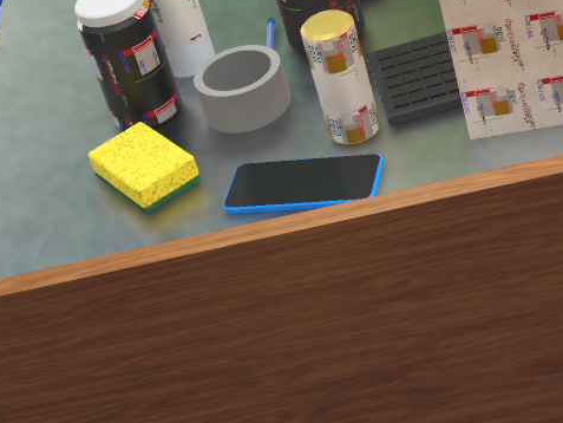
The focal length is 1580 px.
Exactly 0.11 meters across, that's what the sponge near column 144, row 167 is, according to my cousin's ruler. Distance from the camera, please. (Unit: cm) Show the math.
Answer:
True span = 11.0 cm (given)
Edges: (111, 187), (176, 146)
Span in pixels = sqrt((176 - 111)^2 + (187 - 146)^2) = 77 px
Depth = focal length * true span / span in pixels = 1580 * 11.0 / 77 = 225.7 cm
